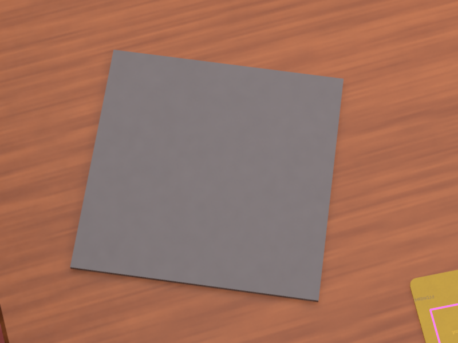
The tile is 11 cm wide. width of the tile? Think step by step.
Actual size ≈ 11.0 cm, as given
Answer: 11.0 cm
